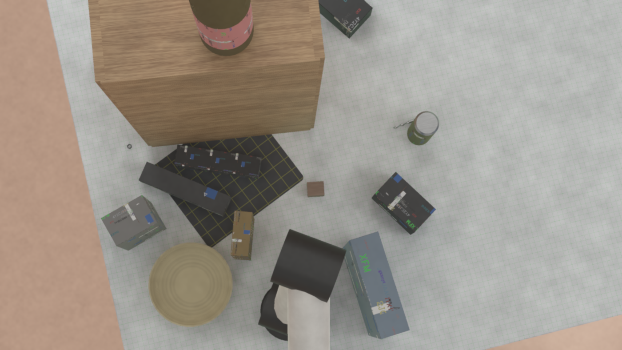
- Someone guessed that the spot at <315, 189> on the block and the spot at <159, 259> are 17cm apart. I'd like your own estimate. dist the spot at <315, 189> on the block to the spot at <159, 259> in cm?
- around 37cm
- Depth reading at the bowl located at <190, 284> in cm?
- around 218cm
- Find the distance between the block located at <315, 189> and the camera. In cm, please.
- around 219cm
